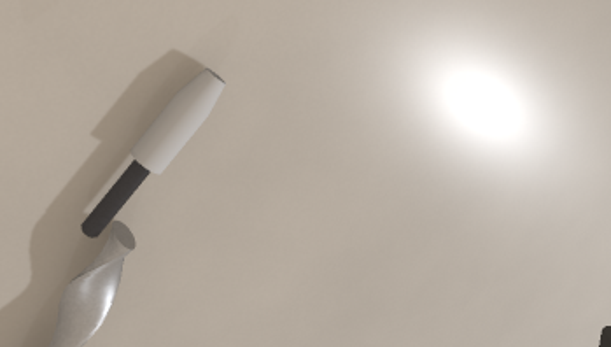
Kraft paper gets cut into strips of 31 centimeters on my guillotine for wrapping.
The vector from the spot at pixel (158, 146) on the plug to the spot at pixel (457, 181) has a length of 9 centimeters.
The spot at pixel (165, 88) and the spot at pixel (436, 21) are 6 centimeters apart.
